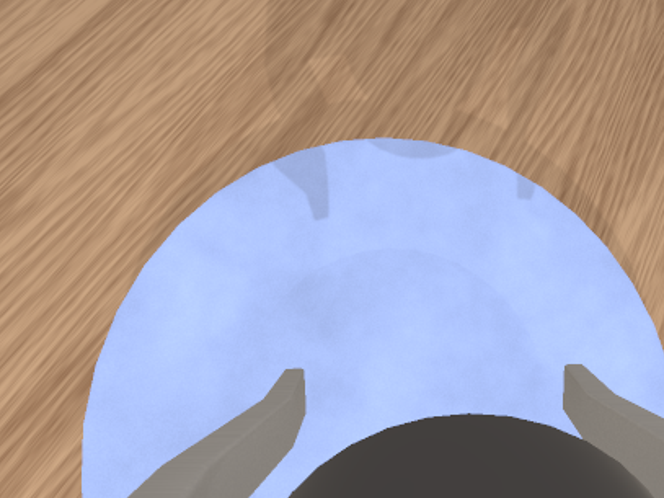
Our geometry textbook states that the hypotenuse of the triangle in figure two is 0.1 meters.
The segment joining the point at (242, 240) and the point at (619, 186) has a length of 0.223 meters.
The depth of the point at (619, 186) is 0.277 meters.
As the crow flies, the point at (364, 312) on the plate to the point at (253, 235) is 0.067 meters.
